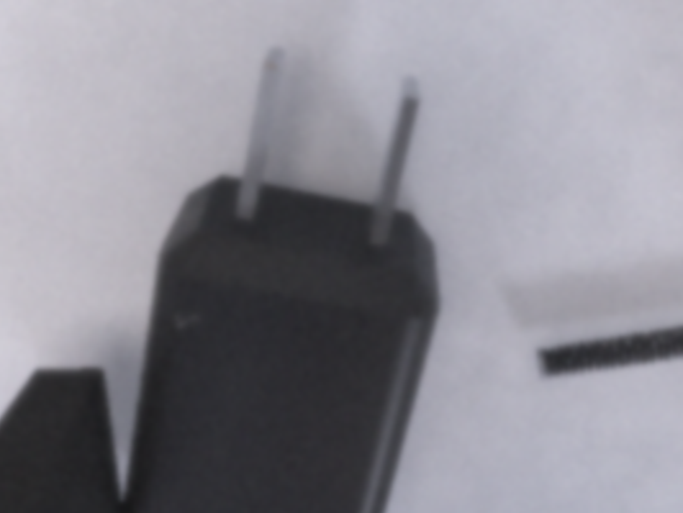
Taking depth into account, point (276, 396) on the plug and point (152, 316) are 1.3 cm apart.
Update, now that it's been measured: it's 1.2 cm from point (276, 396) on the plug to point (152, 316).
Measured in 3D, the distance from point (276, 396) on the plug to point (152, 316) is 1.2 cm.
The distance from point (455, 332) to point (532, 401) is 1.2 cm.
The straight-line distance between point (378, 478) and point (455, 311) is 2.1 cm.
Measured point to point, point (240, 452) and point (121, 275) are 2.4 cm apart.
